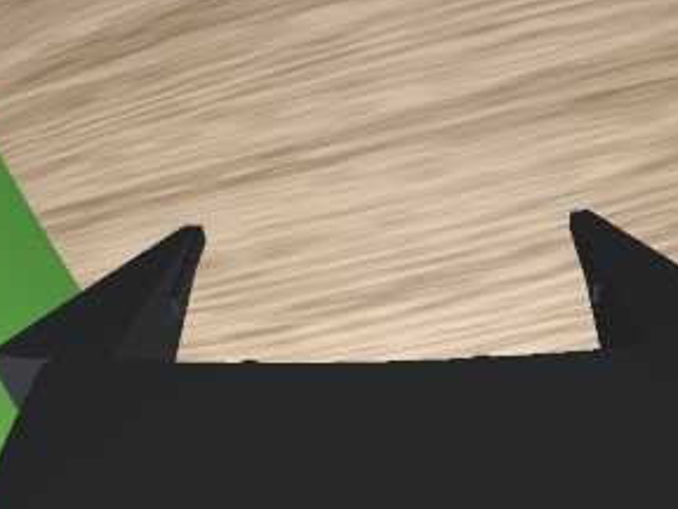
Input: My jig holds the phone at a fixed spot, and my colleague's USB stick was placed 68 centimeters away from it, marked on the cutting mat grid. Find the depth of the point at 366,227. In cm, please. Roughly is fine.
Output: 31 centimeters
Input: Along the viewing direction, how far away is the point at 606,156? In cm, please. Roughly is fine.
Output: 28 centimeters
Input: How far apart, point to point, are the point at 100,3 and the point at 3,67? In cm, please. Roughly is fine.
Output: 6 centimeters
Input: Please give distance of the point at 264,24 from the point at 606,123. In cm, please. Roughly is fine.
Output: 14 centimeters
